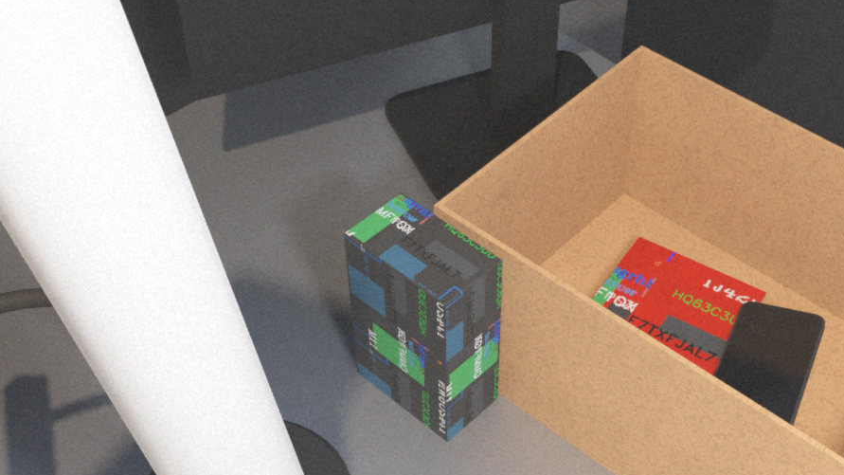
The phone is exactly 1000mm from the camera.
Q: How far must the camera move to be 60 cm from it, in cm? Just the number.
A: 40
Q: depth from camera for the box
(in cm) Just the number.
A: 88.9
